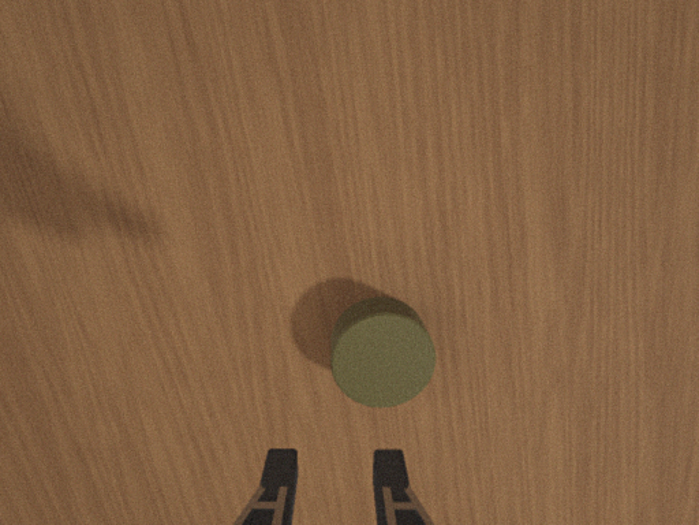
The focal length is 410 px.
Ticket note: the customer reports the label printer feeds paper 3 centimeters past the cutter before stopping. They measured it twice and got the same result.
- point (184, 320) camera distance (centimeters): 20.6
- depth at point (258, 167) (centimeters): 18.7
